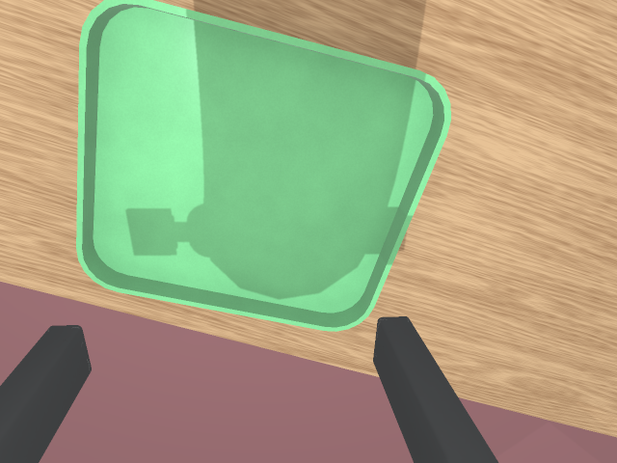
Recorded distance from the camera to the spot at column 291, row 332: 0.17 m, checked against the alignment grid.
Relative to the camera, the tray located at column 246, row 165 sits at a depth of 0.134 m.
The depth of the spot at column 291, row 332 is 0.17 m.
